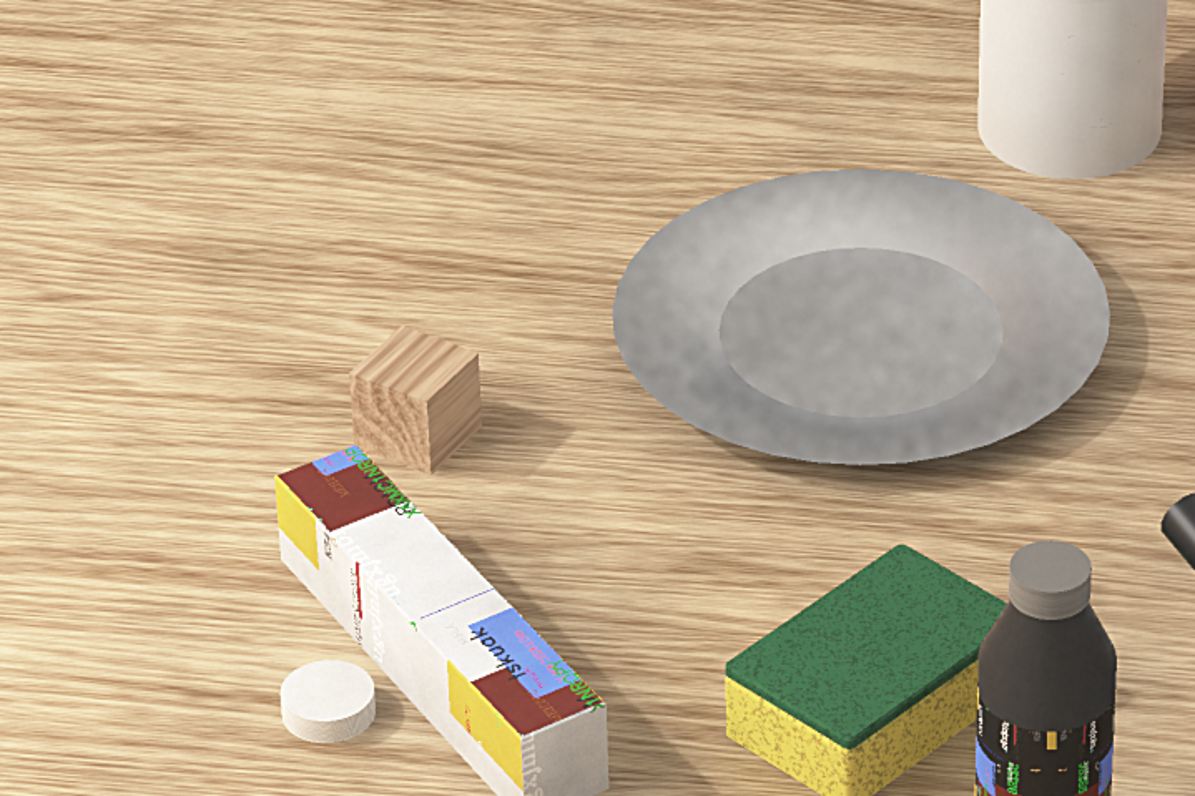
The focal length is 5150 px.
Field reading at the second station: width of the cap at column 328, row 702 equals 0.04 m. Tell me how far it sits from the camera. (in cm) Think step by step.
Real span = 4.0 cm (given)
Edges: (281, 701), (374, 701)
Apparent span = 374 - 281 = 93 px
Depth = focal length · real span / apparent span = 5150 · 4.0 / 93 = 221.5 cm
